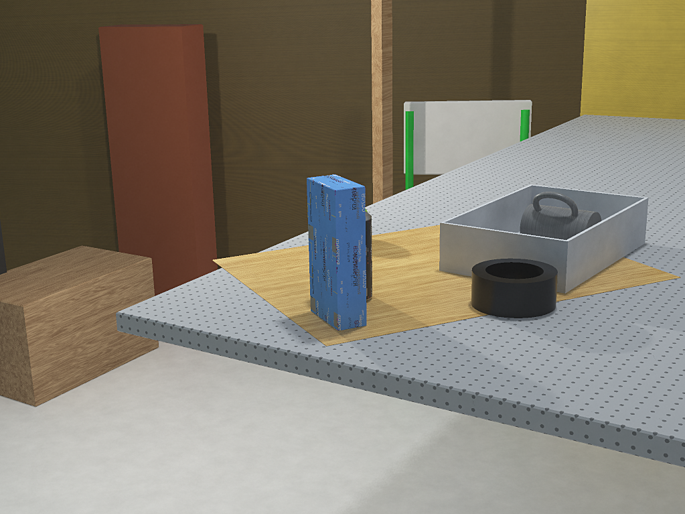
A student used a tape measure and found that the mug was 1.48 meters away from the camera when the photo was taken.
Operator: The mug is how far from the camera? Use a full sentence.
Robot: Relative to the camera, the mug sits at a depth of 1.48 meters.
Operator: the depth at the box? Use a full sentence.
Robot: Along the camera's viewing axis, the box is 1.2 meters out.
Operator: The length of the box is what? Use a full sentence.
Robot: The longest visible dimension of the box is 0.19 meters.
